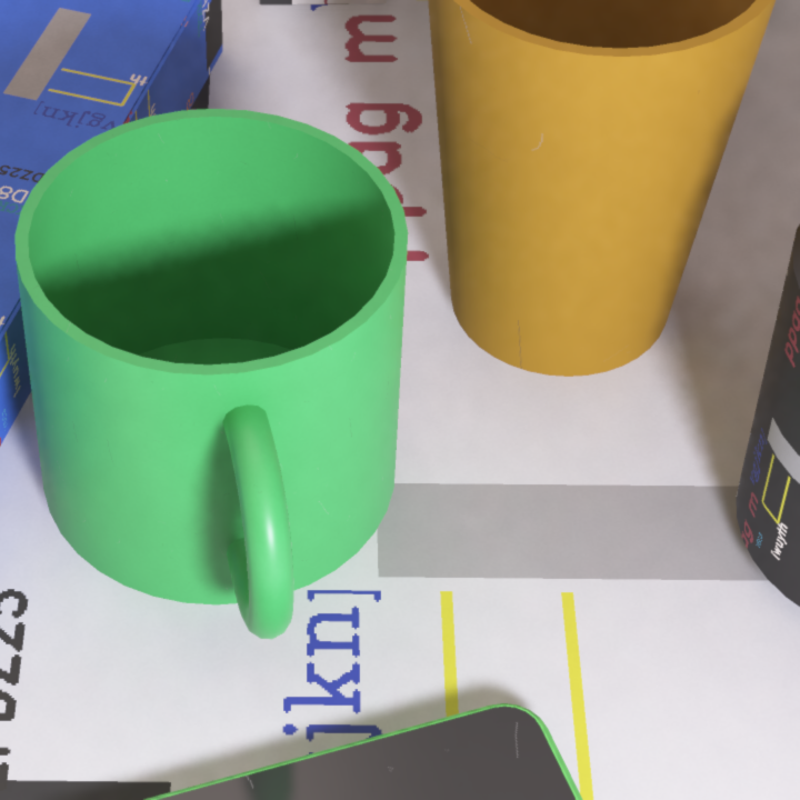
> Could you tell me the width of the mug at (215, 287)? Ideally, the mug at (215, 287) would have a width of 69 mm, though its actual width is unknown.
Around 86 mm
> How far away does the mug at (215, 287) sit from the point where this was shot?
Around 570 mm
